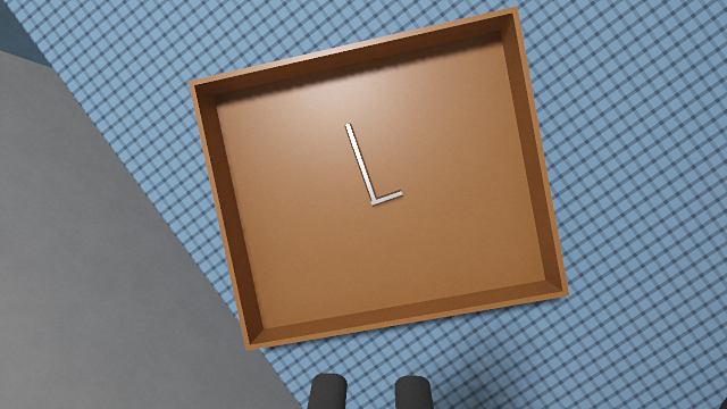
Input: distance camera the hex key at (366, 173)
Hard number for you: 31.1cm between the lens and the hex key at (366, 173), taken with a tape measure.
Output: 31.1cm.
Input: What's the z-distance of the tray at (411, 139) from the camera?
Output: 31.2cm.
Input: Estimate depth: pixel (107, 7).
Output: 32.5cm.
